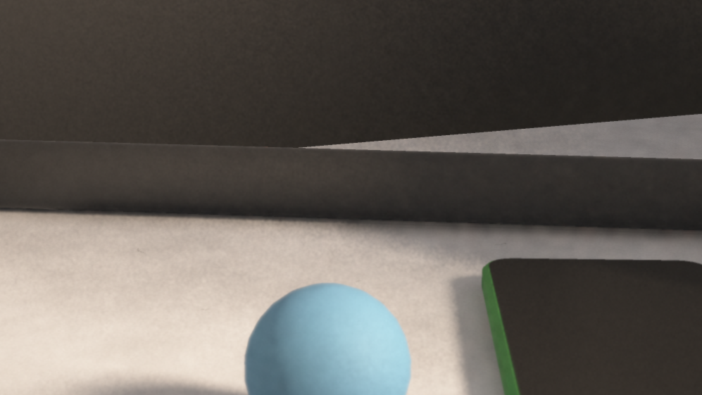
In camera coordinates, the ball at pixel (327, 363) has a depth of 29.2 centimeters.
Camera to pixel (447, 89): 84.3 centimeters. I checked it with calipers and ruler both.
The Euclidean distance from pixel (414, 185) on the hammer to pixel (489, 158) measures 3.1 centimeters.
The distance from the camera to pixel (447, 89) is 84.3 centimeters.
